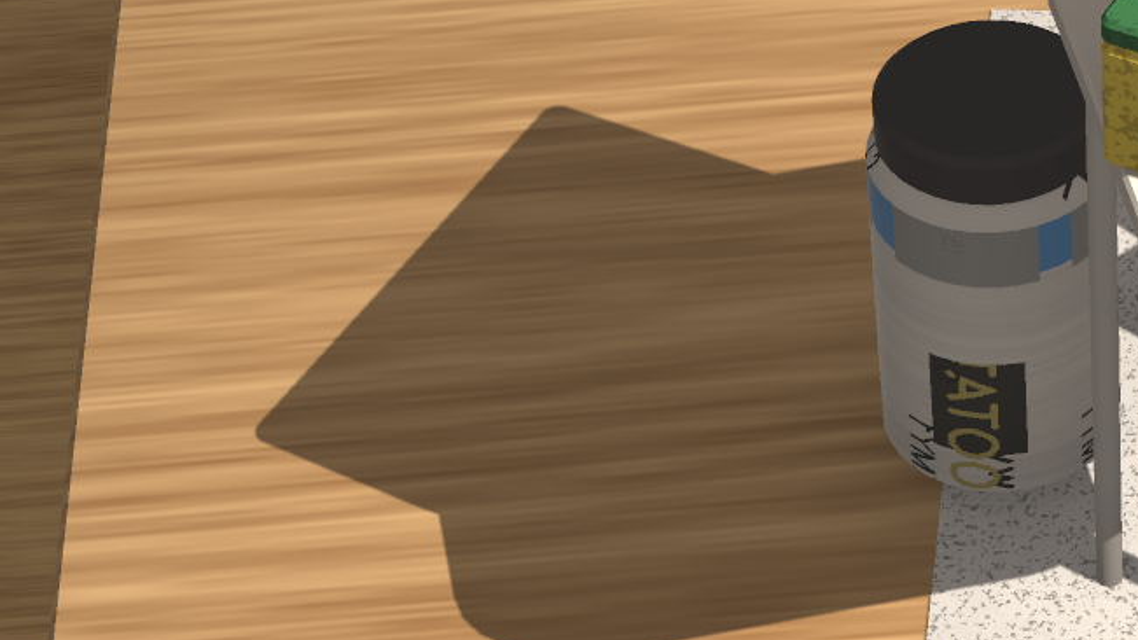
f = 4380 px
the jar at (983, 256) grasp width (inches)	2.2
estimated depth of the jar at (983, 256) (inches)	42.1
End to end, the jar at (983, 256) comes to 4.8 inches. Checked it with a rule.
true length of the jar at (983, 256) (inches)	4.8
